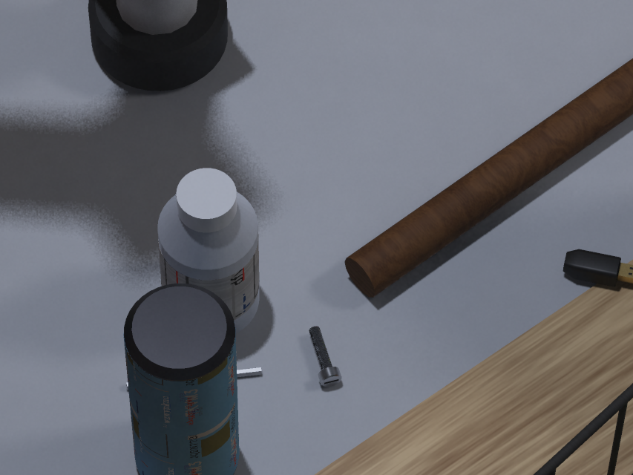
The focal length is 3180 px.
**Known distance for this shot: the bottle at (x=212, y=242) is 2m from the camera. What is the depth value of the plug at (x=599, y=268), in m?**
2.1

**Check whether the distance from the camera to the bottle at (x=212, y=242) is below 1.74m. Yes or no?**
No

